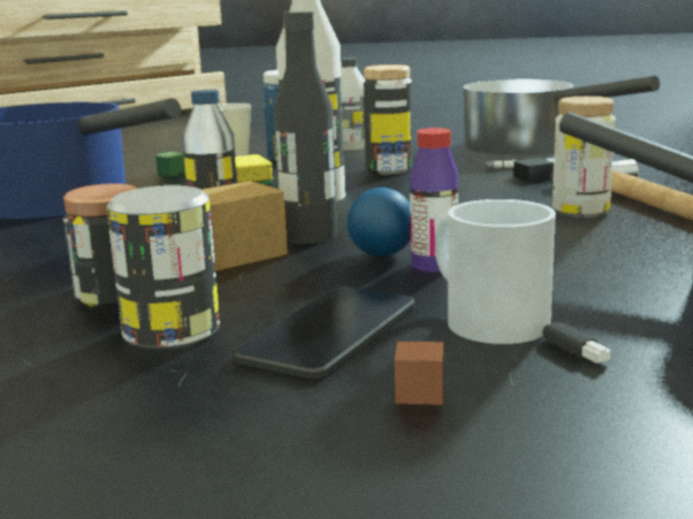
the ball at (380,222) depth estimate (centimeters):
80.4
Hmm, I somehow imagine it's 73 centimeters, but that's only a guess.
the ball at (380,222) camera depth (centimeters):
80.4
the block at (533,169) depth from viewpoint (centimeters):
113.3
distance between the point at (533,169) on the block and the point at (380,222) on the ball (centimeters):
40.2
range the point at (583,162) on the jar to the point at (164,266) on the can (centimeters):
51.1
